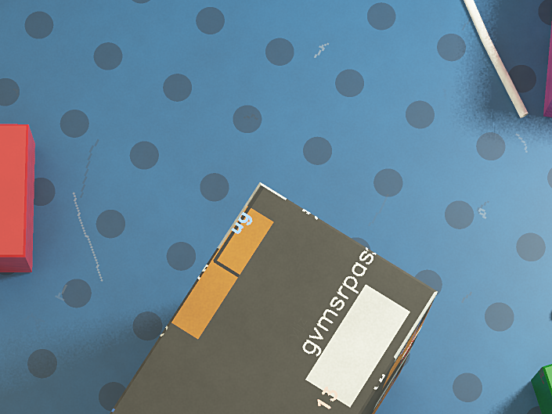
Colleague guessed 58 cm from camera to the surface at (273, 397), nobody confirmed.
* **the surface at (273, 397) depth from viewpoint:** 71.1 cm.
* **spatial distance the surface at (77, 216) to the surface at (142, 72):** 6.3 cm.
